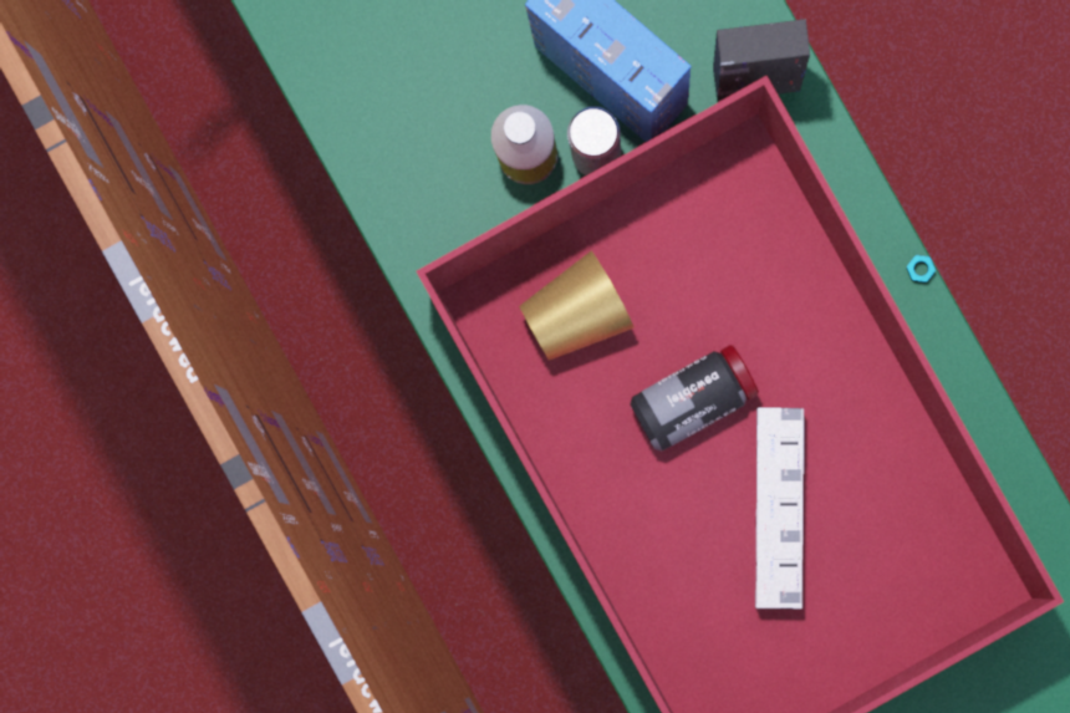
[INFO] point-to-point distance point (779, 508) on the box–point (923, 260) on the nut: 30 centimetres
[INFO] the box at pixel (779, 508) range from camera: 279 centimetres
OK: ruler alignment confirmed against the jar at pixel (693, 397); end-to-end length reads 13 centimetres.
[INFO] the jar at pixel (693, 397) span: 13 centimetres
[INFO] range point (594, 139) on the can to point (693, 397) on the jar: 30 centimetres
